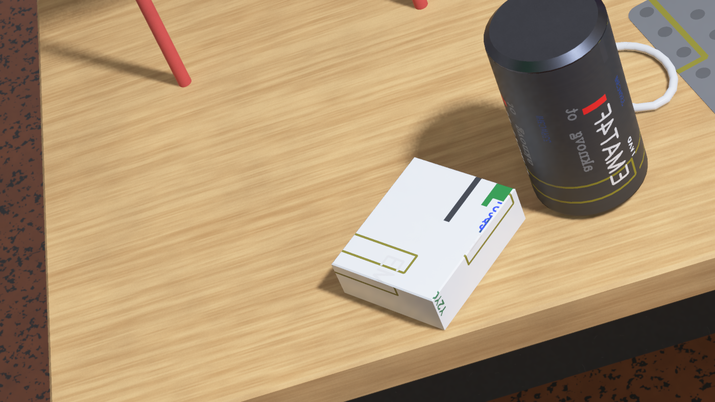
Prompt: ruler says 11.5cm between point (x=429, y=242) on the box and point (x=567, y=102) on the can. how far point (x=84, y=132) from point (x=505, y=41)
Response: Around 35.2cm

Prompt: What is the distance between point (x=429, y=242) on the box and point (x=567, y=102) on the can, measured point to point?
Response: 11.5cm

